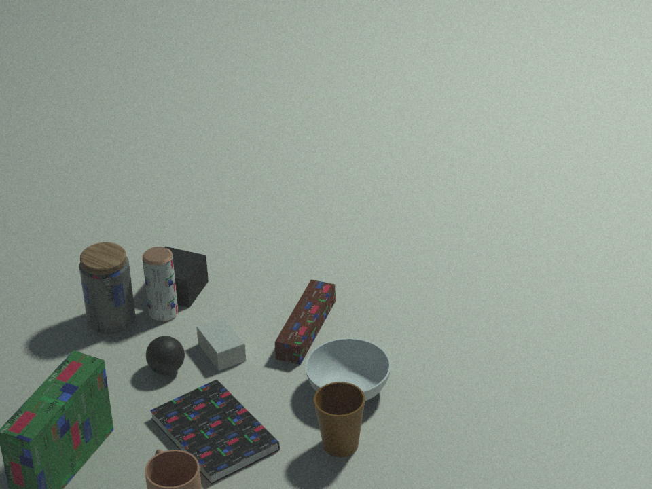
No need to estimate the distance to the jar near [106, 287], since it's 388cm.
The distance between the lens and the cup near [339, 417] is 352cm.
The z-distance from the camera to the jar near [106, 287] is 388cm.
